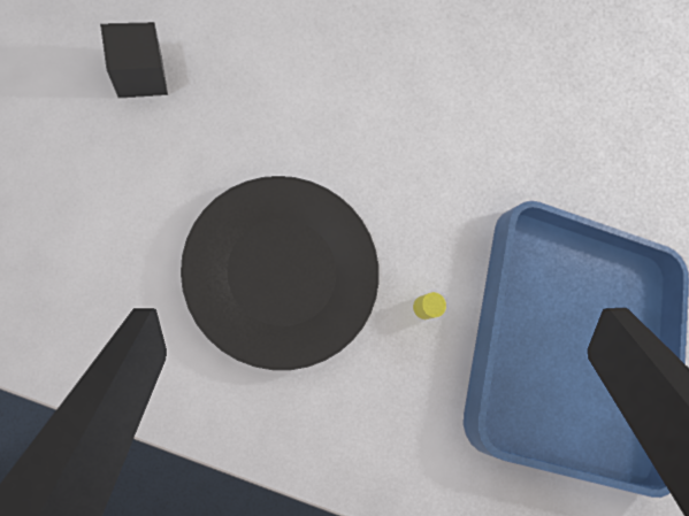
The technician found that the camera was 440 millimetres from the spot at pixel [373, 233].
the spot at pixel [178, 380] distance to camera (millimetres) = 374
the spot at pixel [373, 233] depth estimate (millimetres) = 440
